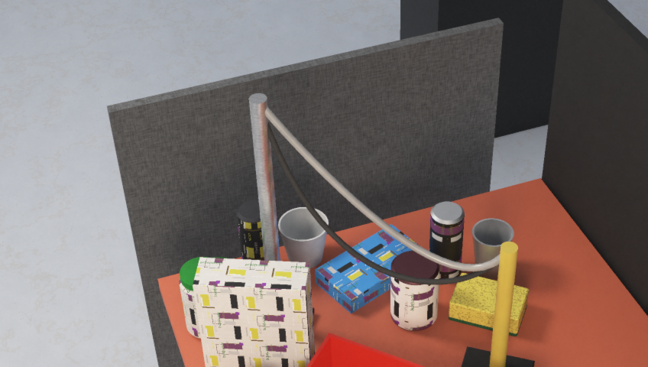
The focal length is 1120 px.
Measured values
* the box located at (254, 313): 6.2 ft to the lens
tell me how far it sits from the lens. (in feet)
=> 6.2 ft
